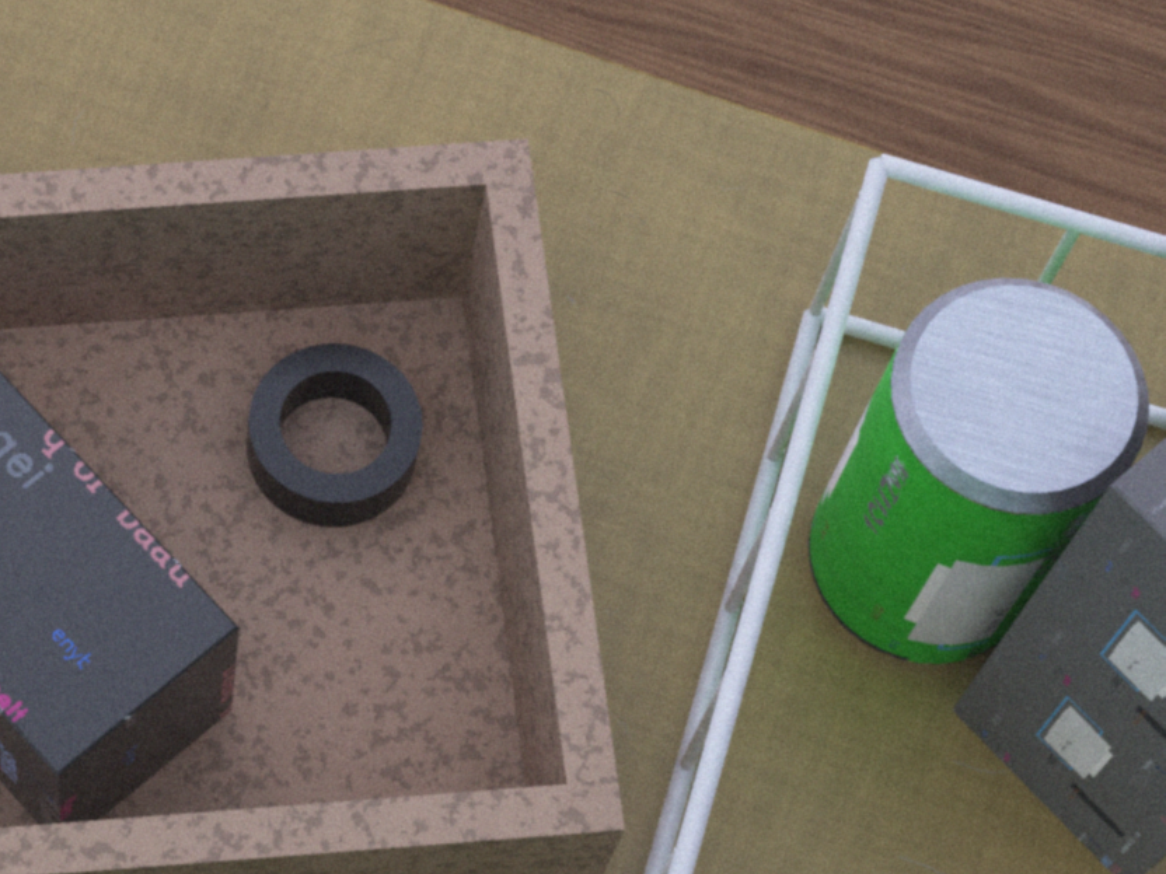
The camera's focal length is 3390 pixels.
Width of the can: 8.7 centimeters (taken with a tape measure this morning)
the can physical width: 8.7 centimeters
